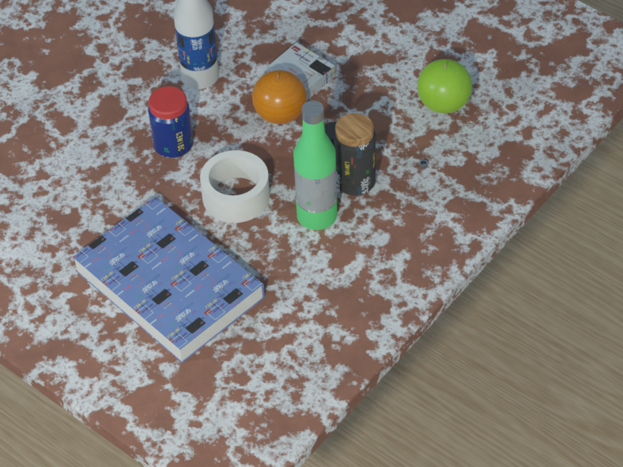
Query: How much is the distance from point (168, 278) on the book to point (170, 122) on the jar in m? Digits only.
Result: 0.26
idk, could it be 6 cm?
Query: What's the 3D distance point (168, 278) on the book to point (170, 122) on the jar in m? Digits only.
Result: 0.26
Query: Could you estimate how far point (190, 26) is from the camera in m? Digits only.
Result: 2.7
